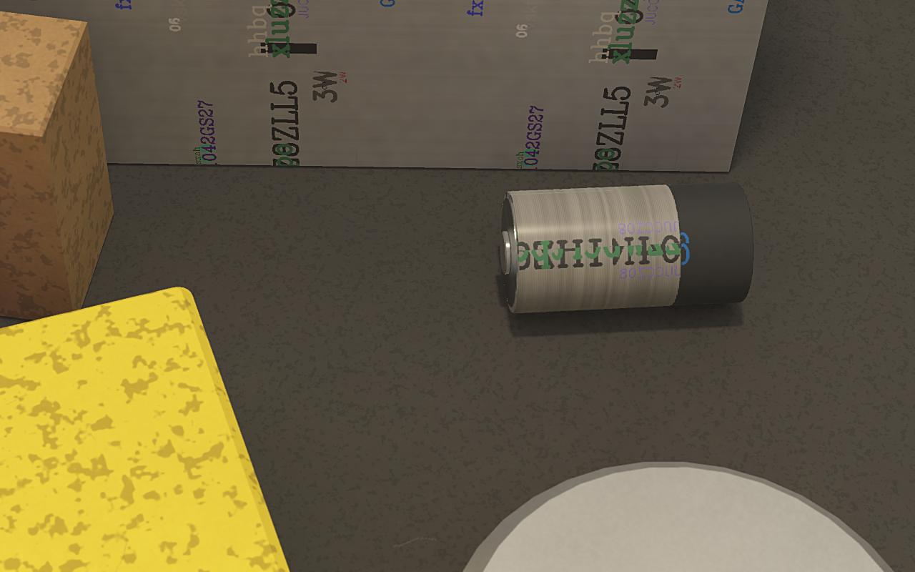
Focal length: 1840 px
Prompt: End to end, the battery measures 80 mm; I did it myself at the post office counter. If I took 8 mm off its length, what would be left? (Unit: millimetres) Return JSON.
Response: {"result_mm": 72}

